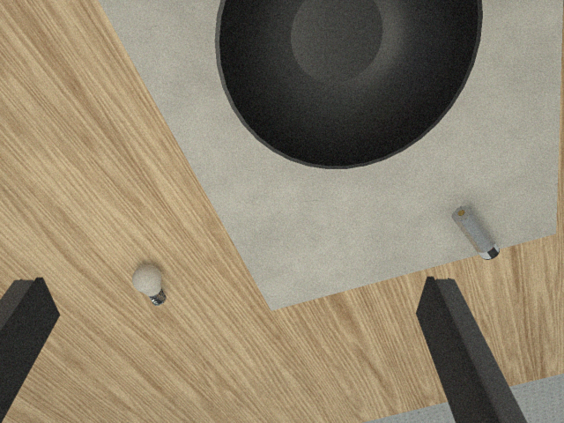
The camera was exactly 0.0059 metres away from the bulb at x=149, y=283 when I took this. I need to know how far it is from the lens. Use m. It looks closer to 0.44 metres, so I'd double-check that 0.0059 metres.
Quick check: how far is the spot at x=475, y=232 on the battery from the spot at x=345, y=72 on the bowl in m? approx. 0.217 metres
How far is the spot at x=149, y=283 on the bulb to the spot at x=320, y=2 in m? approx. 0.322 metres
